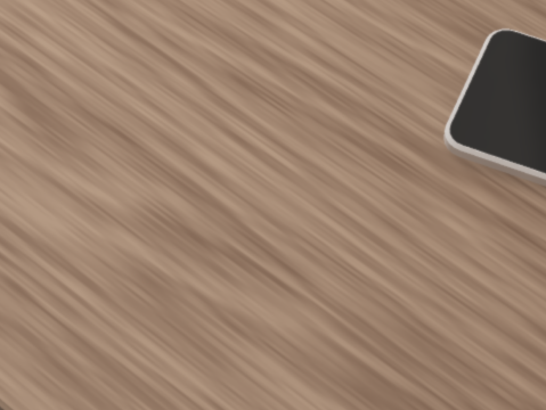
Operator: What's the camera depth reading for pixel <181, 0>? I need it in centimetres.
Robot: 67 centimeters
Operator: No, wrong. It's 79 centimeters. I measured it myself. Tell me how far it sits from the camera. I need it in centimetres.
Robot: 79 centimeters
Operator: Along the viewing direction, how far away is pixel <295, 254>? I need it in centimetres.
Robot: 70 centimeters
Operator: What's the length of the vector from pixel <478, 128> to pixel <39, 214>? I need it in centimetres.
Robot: 23 centimeters
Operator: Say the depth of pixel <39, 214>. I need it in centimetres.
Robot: 71 centimeters
